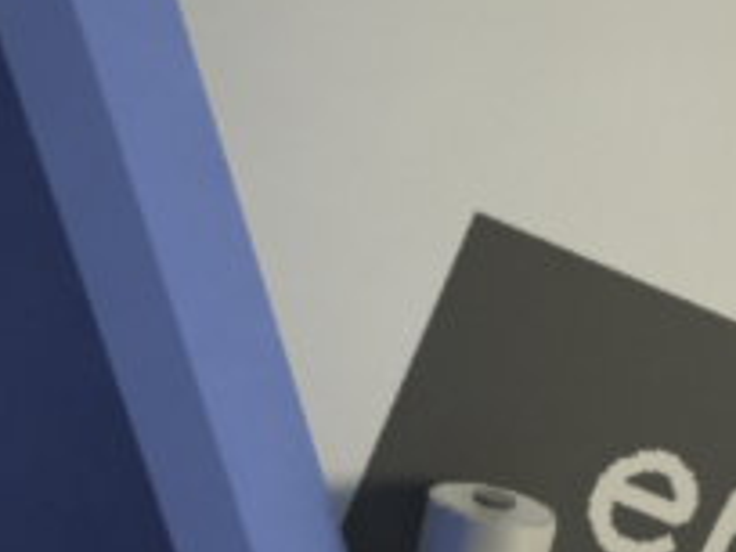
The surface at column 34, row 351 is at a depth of 166mm.
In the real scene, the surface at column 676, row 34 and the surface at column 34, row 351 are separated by 117mm, point to point.
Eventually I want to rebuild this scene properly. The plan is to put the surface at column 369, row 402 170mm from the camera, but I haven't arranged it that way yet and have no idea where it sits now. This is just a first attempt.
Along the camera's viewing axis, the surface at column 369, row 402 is 169mm out.
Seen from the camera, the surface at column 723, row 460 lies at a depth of 168mm.
